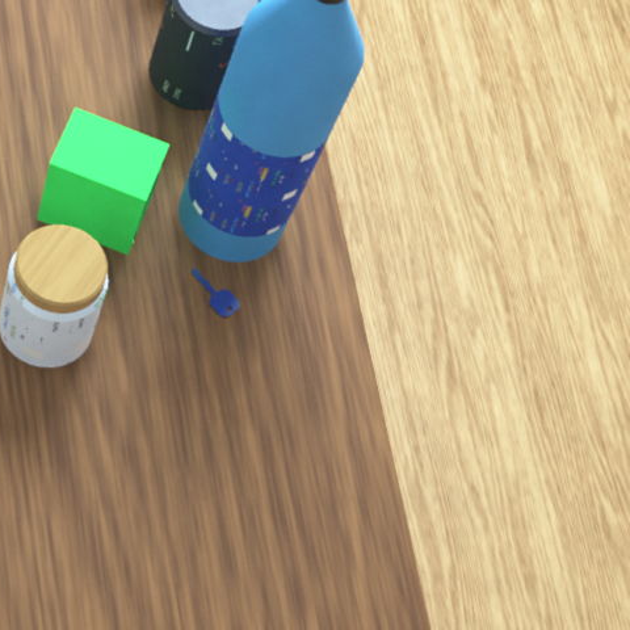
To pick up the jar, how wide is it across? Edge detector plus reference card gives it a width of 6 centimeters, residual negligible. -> 6 centimeters
